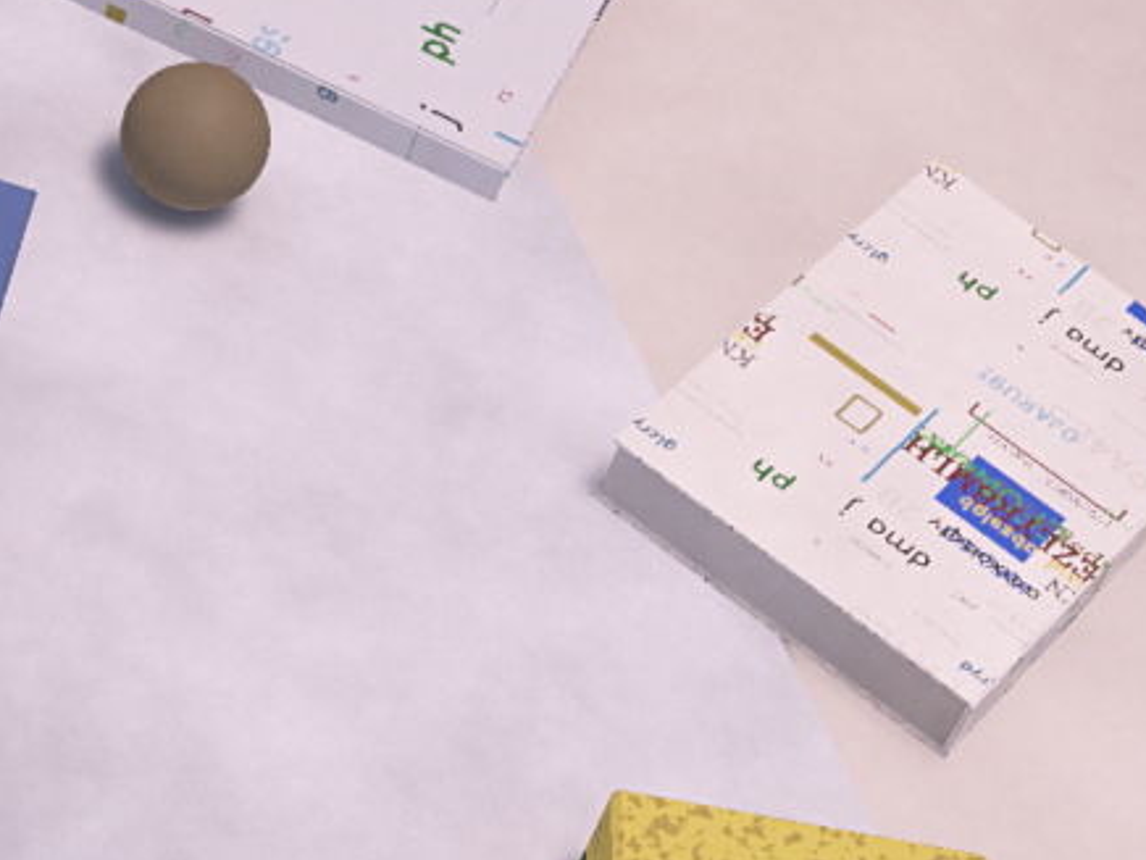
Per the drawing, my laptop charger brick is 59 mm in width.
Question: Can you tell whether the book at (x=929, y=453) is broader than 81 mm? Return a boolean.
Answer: true

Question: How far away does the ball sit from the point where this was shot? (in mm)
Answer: 1148

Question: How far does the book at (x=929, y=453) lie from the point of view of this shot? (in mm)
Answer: 1184

